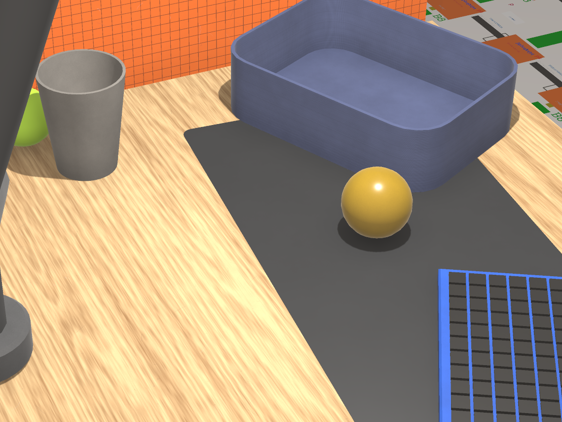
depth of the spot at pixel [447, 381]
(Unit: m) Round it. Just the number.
1.23

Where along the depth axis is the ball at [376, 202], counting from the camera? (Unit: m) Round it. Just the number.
1.38

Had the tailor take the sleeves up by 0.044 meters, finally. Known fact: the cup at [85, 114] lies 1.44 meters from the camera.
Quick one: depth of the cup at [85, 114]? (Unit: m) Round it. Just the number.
1.44

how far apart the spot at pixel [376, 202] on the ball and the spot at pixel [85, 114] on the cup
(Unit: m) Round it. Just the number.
0.31

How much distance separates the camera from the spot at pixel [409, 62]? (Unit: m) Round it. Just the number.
1.68

